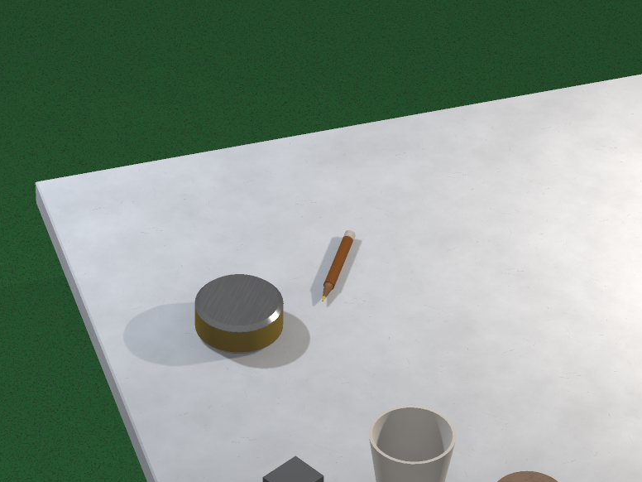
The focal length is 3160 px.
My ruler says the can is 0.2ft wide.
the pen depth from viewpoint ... 7.4ft.
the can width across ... 0.2ft.
